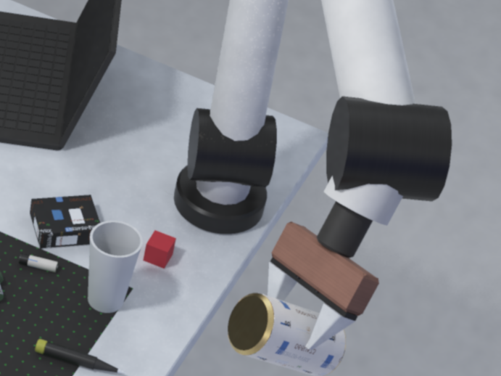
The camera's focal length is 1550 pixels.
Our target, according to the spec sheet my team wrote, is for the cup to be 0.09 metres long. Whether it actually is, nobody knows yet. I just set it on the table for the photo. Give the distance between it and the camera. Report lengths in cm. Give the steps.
Real span ≈ 12.1 cm
Edges: (113, 311), (117, 220)
Span in pixels = √((117 - 113)² + (311 - 220)²) = 91 px
Depth = focal length · real span / span in pixels = 1550 · 12.1 / 91 = 206.1 cm
